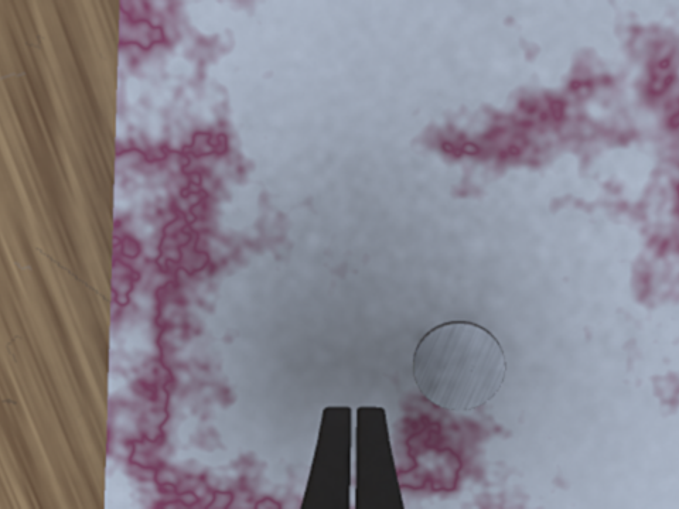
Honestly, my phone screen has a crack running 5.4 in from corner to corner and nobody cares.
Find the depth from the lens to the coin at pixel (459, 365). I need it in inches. 6.4
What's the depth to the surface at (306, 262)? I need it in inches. 6.4
